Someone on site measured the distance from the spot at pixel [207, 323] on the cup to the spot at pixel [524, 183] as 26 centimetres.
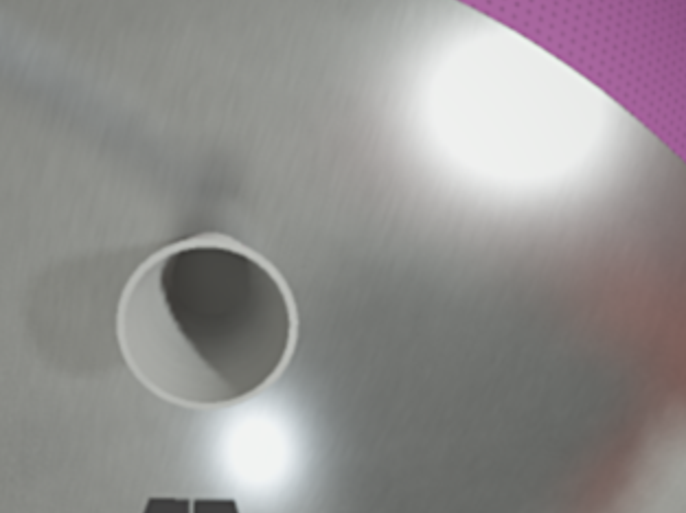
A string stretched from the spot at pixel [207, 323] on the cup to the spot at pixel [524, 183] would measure 26 centimetres.
